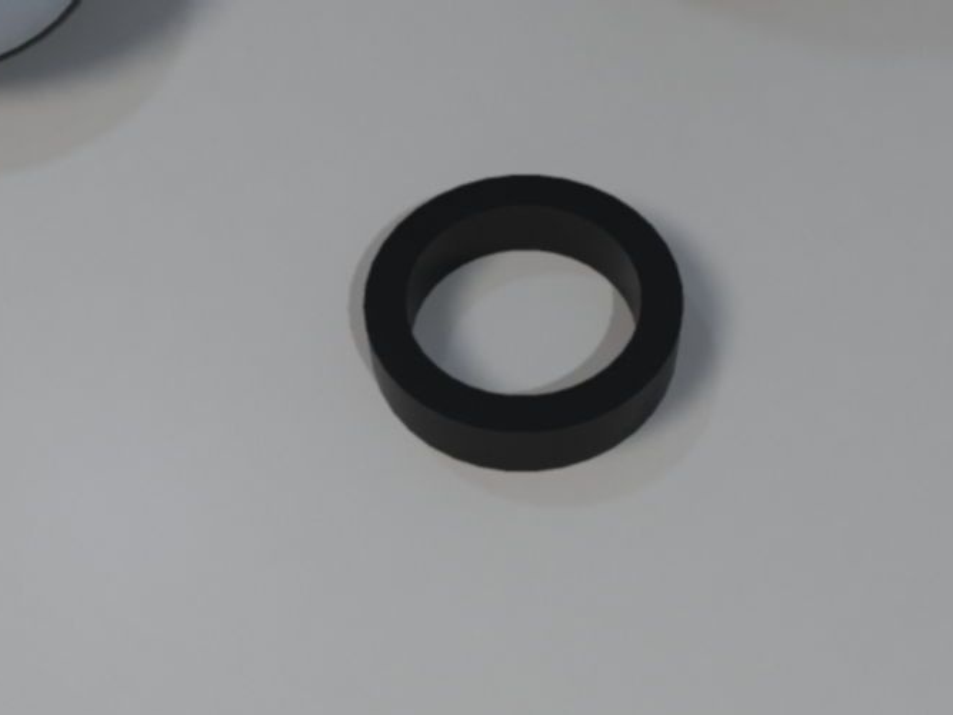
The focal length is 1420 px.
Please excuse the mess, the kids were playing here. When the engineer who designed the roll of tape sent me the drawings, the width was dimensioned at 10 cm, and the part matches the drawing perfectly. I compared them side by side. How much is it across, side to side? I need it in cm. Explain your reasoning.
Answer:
Actual span = 10.0 cm (your figure)
So the width is 10.0 cm.
